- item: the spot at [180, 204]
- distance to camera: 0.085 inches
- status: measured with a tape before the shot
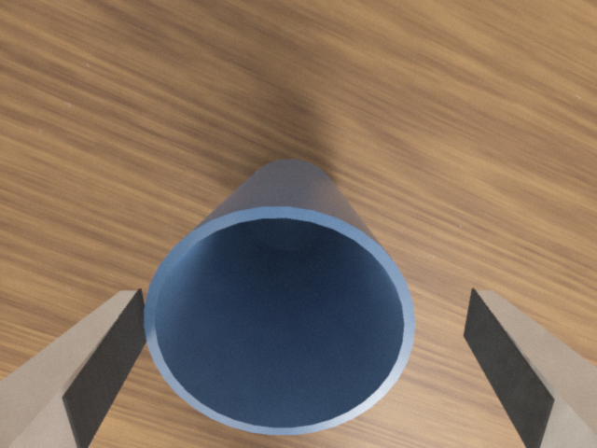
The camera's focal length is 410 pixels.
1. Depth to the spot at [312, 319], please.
~6.6 inches
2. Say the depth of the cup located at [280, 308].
~6.9 inches
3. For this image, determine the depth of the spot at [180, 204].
0.085 inches can't be right. It looks like about 8.5 inches.
